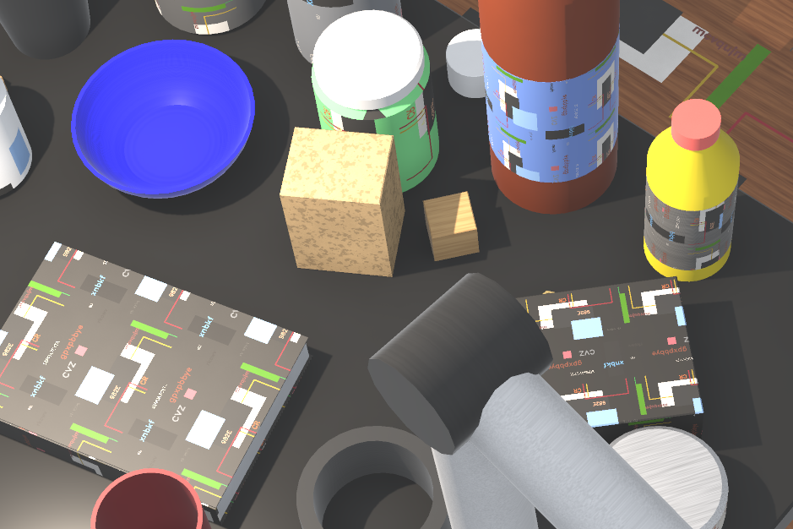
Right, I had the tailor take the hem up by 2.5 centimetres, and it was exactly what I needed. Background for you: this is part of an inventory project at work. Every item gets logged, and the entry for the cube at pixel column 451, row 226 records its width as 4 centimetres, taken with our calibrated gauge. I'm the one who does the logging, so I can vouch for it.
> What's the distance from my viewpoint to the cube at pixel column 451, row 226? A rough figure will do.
Approximately 170 centimetres
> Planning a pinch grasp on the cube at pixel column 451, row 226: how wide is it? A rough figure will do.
4 centimetres
